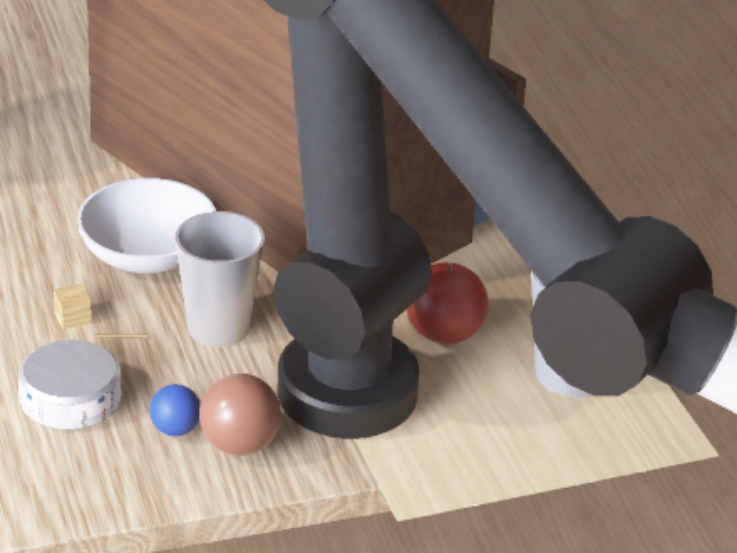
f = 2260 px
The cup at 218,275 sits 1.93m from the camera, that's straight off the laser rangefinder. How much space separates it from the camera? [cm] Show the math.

Distance = 193.0 cm (given)
There's nothing to calculate: the depth is 193.0 cm.
